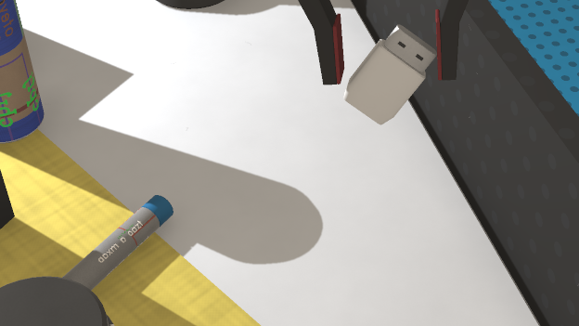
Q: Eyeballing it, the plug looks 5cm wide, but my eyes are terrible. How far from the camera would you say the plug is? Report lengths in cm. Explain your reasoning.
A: Actual span ≈ 2.4 cm
Edges: (367, 57), (412, 92)
Apparent span = √((412 - 367)² + (92 - 57)²) = 57 px
Focal length ≈ 920 px
Depth = focal length × actual span / apparent span = 920 × 2.4 / 57 = 38.7 cm
